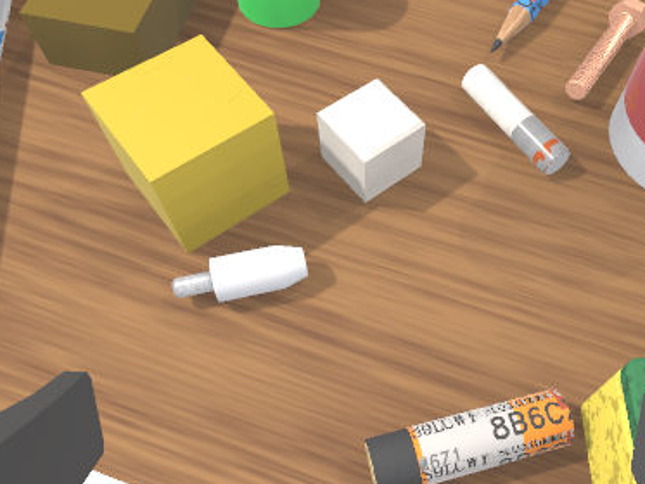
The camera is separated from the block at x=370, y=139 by 18 centimetres.
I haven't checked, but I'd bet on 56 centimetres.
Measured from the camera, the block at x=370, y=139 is 18 centimetres away.
